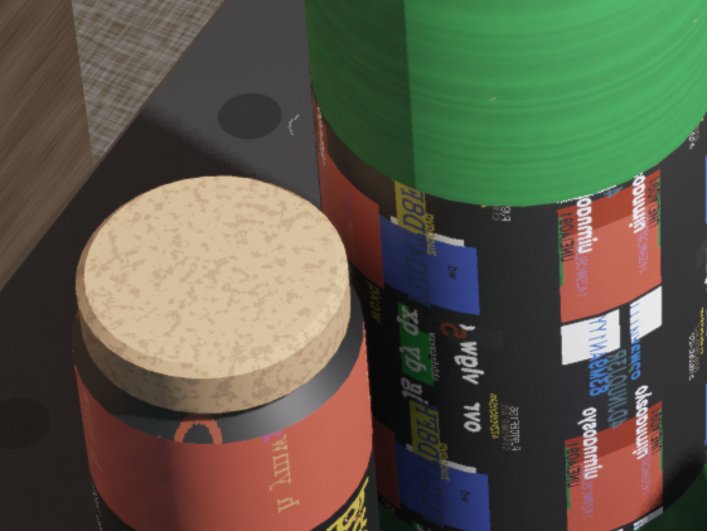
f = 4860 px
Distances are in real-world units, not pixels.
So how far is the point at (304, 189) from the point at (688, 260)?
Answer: The distance is about 20 centimetres.
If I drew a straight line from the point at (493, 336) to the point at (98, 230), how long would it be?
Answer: ~8.7 centimetres
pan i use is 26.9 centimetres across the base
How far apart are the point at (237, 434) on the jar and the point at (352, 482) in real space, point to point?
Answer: Around 4.3 centimetres, point to point.
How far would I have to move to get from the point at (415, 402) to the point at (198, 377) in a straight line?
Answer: The distance is about 7.9 centimetres.
